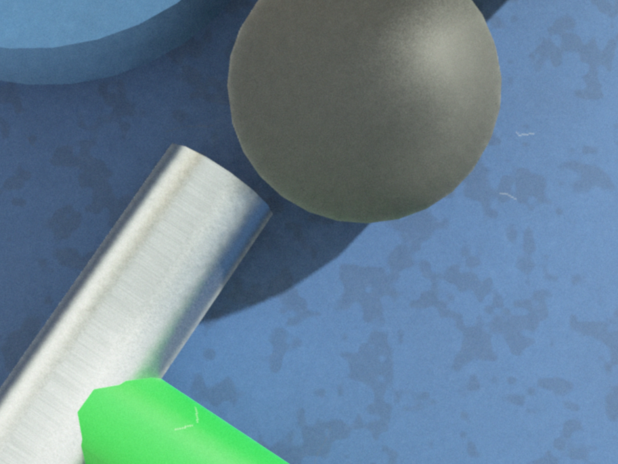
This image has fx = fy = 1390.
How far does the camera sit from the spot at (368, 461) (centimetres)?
approx. 30.2 cm
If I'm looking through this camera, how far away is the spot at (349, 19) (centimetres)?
approx. 26.4 cm
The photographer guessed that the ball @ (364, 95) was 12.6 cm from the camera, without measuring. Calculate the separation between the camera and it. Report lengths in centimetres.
approx. 26.2 cm
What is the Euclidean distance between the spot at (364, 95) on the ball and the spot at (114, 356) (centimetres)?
approx. 7.3 cm
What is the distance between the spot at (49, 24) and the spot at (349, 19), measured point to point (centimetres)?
approx. 7.2 cm
